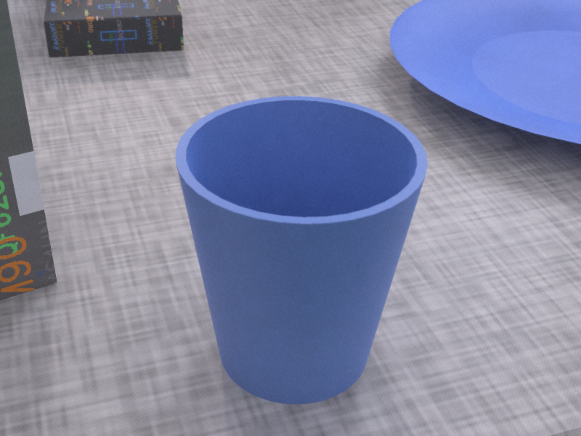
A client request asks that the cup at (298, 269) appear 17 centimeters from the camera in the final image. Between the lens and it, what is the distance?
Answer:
about 21.6 centimeters
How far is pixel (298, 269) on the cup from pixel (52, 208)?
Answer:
about 16.8 centimeters
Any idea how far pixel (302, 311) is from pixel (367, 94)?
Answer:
about 24.2 centimeters
